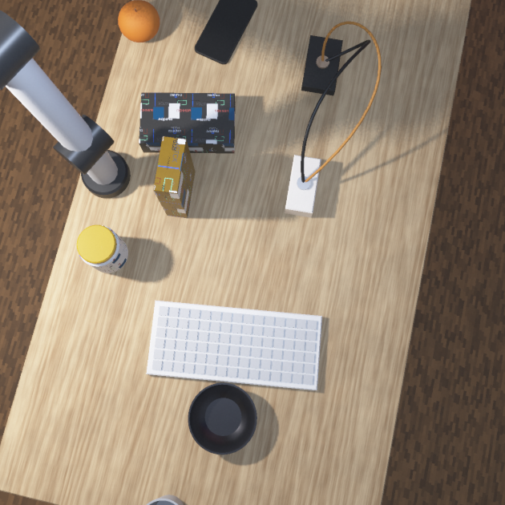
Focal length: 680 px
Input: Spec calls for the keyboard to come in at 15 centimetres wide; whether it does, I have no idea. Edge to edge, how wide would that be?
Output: Approx. 12.8 centimetres.
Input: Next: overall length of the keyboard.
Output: Approx. 30 centimetres.
